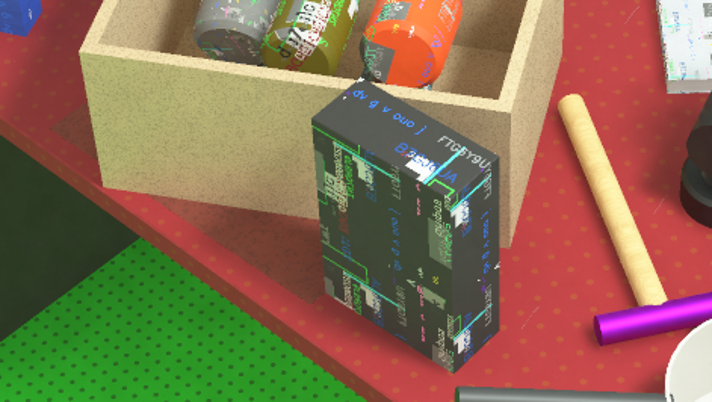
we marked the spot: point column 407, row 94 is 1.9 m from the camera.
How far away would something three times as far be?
5.7 m.
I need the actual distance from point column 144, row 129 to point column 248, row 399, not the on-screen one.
Roughly 0.75 m.
